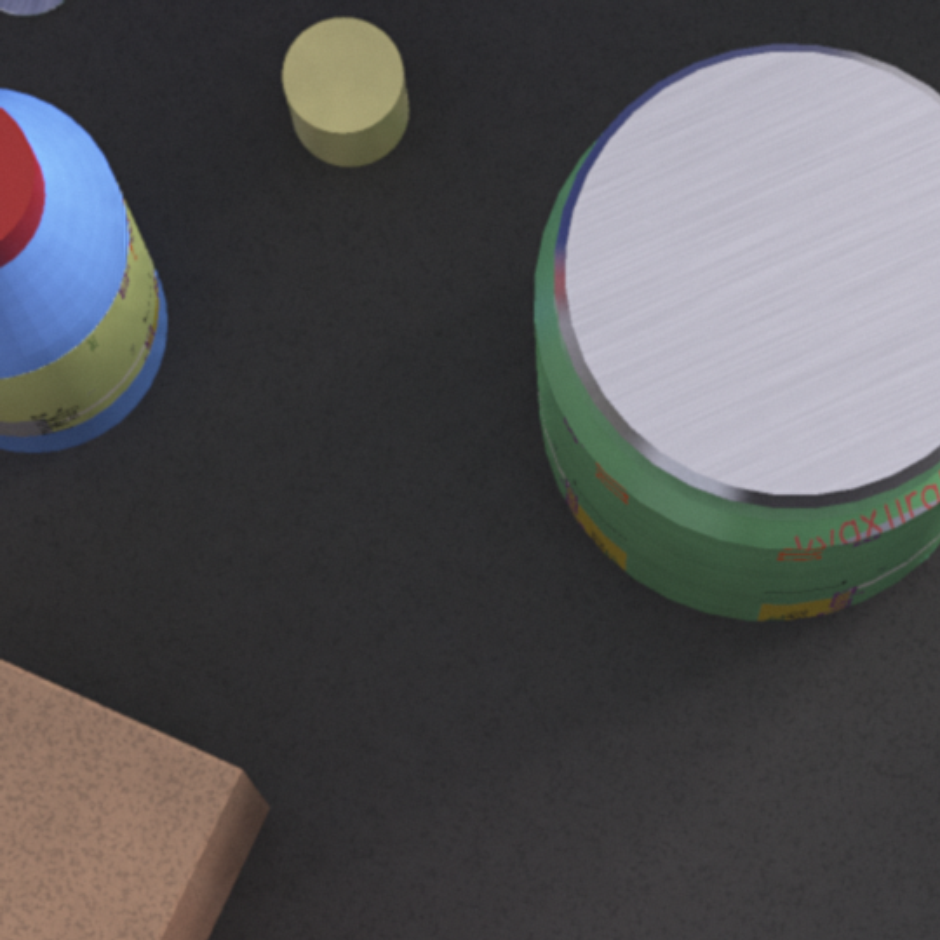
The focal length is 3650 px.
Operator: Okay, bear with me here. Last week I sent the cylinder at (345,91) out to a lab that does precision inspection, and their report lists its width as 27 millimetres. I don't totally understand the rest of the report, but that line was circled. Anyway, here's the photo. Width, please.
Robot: 27 millimetres, as you mentioned.
